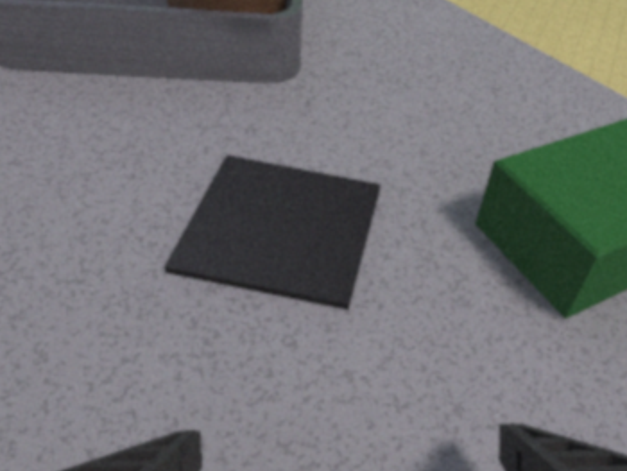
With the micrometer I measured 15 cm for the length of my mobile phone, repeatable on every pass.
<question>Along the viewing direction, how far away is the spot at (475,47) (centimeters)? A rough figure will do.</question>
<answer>~30 cm</answer>
